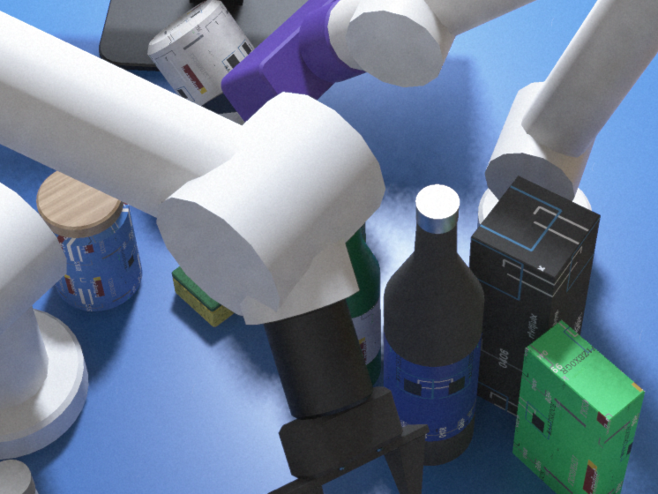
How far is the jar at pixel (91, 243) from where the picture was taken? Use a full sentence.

Measured from the camera, the jar at pixel (91, 243) is 133.8 cm away.

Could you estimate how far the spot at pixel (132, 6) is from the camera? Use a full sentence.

Seen from the camera, the spot at pixel (132, 6) lies at a depth of 164 cm.

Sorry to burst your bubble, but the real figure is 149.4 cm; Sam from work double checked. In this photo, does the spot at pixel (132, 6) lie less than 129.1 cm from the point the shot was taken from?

no

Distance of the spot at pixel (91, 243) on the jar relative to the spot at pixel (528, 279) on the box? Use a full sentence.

The Euclidean distance from the spot at pixel (528, 279) on the box to the spot at pixel (91, 243) on the jar measures 34.7 cm.

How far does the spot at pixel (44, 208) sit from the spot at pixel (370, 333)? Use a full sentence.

Taking depth into account, the spot at pixel (370, 333) and the spot at pixel (44, 208) are 26.7 cm apart.

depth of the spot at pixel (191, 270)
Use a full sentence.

The distance from the camera to the spot at pixel (191, 270) is 97.1 cm.

